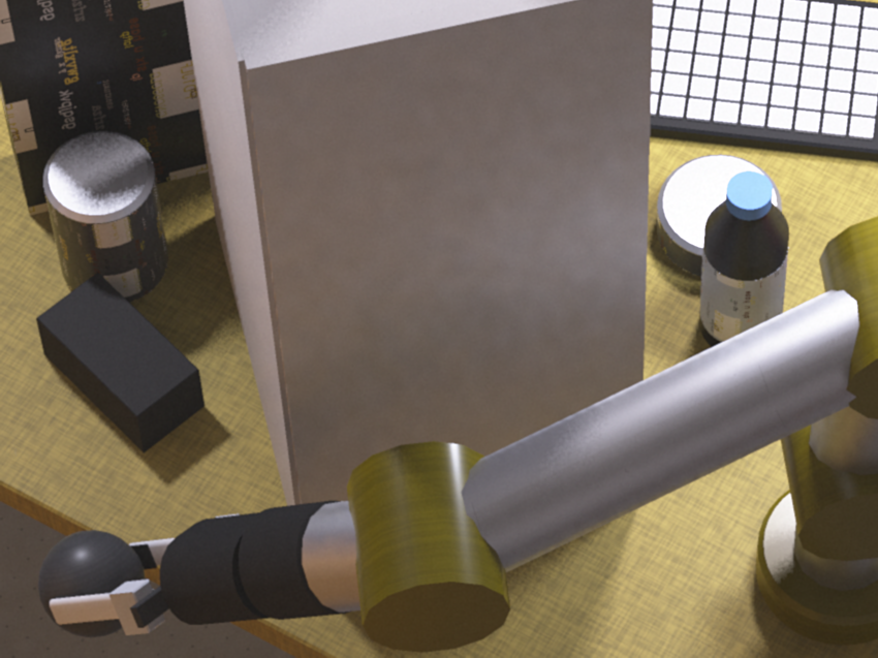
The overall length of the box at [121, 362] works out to 0.12 meters.
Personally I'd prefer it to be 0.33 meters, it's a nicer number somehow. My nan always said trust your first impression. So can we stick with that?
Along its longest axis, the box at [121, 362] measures 0.12 meters.
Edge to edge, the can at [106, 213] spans 0.07 meters.
